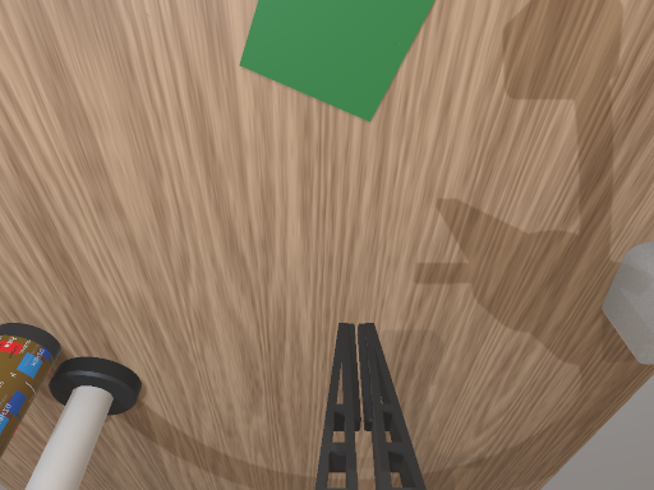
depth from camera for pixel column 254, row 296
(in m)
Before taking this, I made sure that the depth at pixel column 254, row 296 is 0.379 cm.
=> Roughly 0.379 m. The 0.379 cm figure must have the wrong number or unit.
